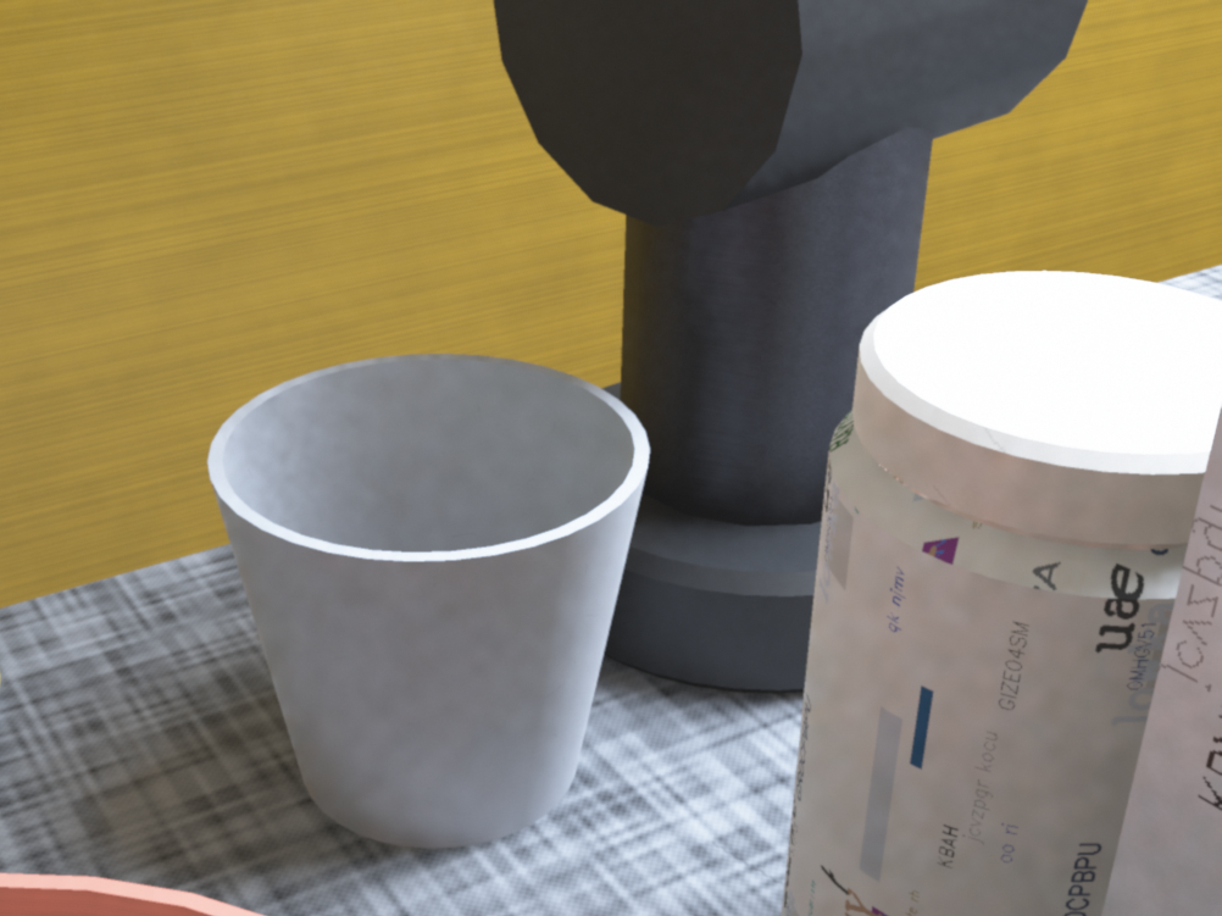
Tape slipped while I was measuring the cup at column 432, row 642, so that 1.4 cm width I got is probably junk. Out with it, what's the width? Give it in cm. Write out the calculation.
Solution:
Distance from the camera ≈ 35.4 cm
Opposite edges: (264, 648), (631, 535)
Span in the image = sqrt((631 - 264)^2 + (648 - 535)^2) = 384 px
Focal length ≈ 1720 px
Physical span = distance from the camera * span in the image / focal length = 35.4 * 384 / 1720 = 7.9 cm
